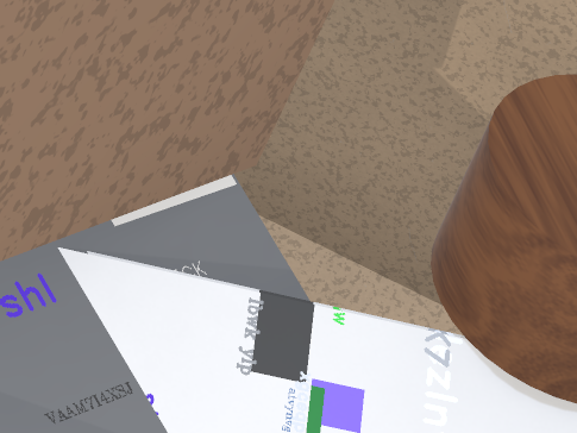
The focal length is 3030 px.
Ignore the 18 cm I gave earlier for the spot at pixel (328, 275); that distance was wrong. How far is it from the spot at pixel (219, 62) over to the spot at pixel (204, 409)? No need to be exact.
around 6 cm
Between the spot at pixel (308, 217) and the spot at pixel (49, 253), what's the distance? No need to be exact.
around 17 cm
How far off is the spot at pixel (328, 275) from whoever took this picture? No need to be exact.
around 67 cm
